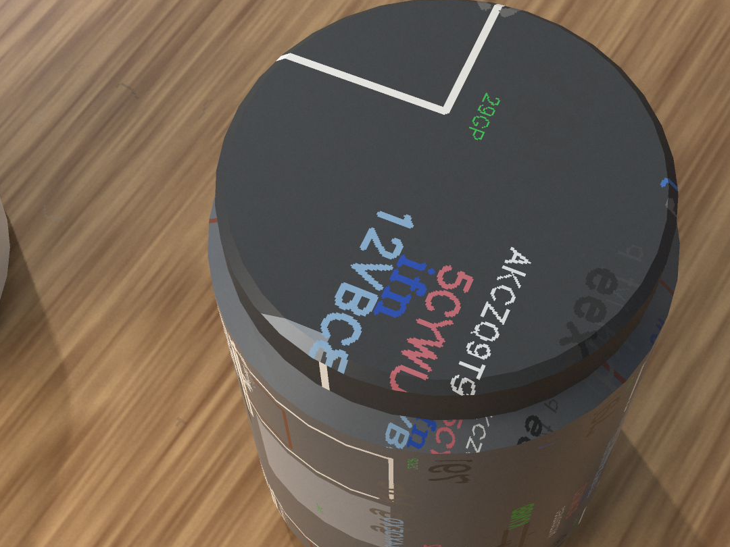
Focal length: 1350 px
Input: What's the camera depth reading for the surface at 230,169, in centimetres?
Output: 23.8 centimeters, roughly.
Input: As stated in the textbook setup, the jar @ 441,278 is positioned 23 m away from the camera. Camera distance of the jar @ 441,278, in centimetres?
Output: I think there's been a mix-up: it looks like 22.7 centimeters, not 23 m.
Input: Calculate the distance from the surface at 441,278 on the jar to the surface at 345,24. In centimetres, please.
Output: I get 5.6 centimeters.
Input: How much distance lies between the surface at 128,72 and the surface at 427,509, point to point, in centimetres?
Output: It's about 19.9 centimeters.
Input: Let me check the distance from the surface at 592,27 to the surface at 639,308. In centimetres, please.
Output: Somewhere around 20.4 centimeters.
